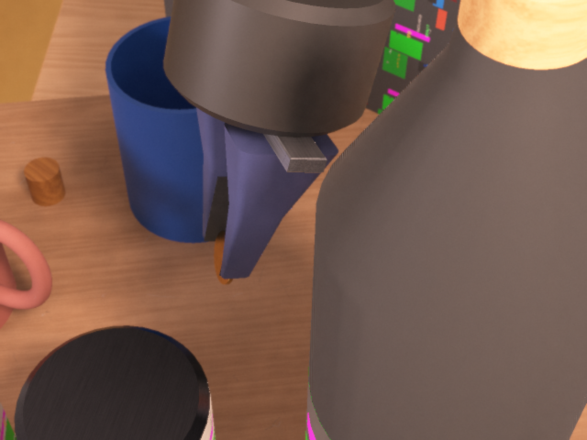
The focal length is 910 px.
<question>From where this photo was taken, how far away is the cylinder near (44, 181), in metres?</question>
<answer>0.544 m</answer>
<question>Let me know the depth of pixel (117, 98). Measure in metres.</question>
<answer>0.479 m</answer>
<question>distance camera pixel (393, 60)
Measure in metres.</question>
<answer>0.58 m</answer>
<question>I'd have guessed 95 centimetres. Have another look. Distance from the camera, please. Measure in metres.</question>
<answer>0.58 m</answer>
